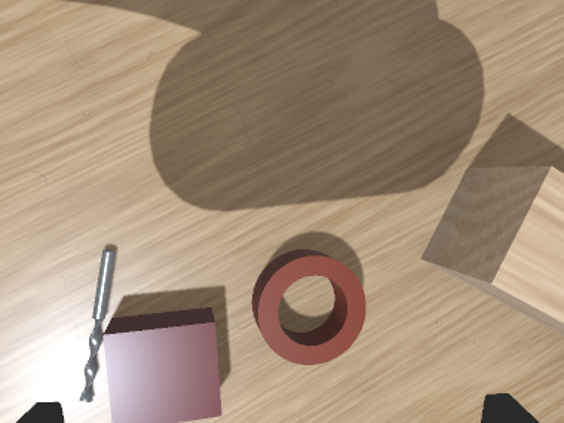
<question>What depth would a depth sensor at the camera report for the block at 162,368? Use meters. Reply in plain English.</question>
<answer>The block at 162,368 is at a depth of 0.198m.</answer>
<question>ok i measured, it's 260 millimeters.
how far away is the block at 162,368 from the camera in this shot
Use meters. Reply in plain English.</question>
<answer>Along the camera's viewing axis, the block at 162,368 is 0.26m out.</answer>
